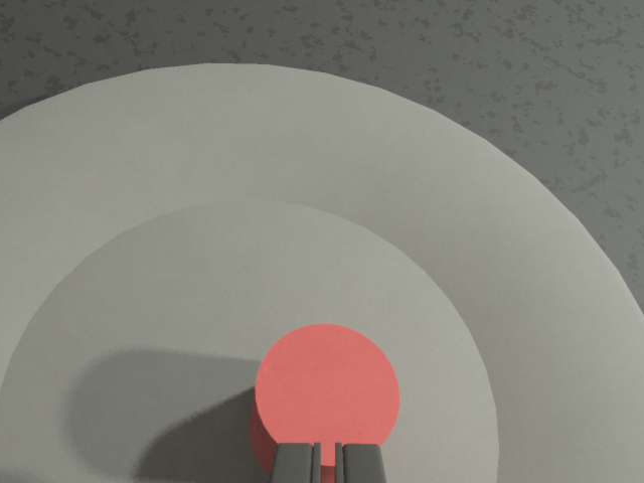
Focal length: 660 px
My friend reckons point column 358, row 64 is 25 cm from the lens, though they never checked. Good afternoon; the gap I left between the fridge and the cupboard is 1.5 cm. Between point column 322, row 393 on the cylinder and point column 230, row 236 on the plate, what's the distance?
8 cm
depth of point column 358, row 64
29.6 cm
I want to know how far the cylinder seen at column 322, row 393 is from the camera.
17.4 cm
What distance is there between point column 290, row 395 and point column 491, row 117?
17.2 cm
